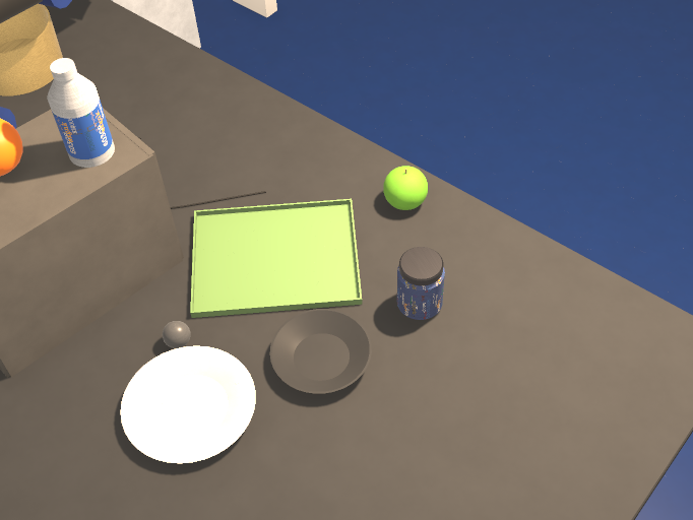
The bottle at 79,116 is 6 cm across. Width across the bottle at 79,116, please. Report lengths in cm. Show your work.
Actual span ~ 6.0 cm (from the question)
So the width is 6.0 cm.
